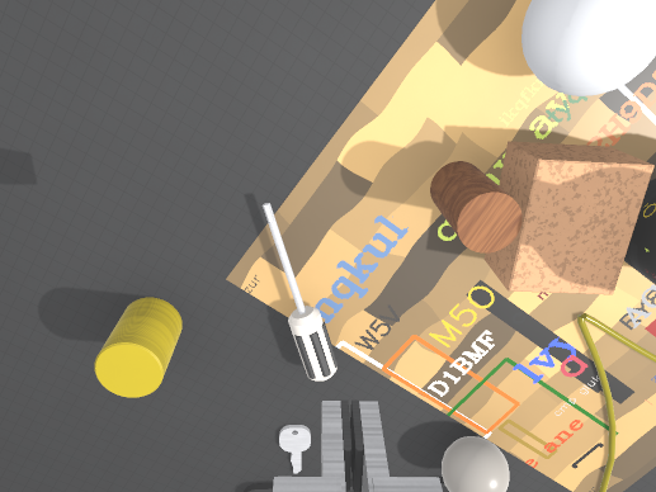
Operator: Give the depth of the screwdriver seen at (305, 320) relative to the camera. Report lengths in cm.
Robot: 29.3 centimeters from the camera.
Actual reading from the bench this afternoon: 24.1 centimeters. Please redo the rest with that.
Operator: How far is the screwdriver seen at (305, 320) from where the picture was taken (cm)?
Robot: According to the information above, 24.1 centimeters.
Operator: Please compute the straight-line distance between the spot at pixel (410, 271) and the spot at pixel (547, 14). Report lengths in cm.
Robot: It comes to 12.2 centimeters.
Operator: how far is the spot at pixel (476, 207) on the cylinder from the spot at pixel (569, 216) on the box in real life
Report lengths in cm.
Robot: 4.4 centimeters
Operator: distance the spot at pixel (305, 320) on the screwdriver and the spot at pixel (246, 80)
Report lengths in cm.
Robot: 10.8 centimeters
